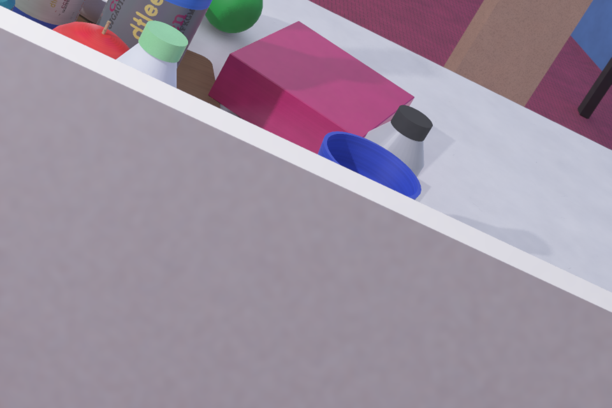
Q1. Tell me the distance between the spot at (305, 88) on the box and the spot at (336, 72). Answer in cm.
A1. 7.4 cm

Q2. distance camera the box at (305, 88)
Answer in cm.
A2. 122 cm

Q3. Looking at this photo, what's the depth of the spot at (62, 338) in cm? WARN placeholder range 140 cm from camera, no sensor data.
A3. 64.7 cm

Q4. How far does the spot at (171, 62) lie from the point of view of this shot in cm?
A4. 95.3 cm

